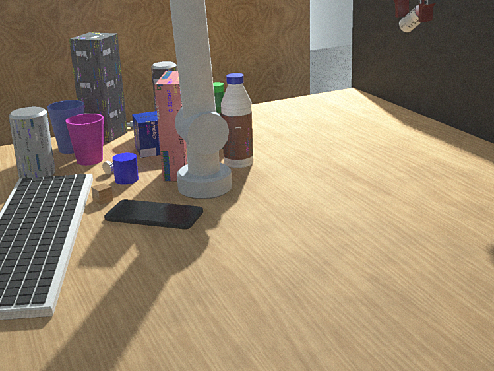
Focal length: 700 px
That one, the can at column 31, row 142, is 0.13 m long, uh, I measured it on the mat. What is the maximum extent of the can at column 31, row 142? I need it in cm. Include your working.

True span ≈ 13.0 cm (your figure)
There's nothing to calculate: the length is 13.0 cm.
